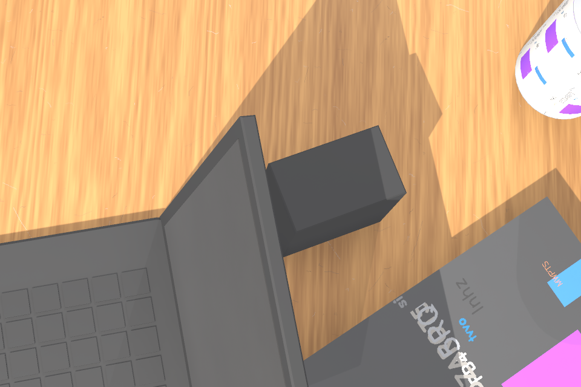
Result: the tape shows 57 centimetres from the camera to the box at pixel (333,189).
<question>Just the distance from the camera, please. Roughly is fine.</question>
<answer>57 centimetres</answer>
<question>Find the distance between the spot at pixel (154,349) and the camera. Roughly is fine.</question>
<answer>60 centimetres</answer>
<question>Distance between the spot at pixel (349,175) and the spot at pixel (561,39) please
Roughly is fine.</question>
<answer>15 centimetres</answer>
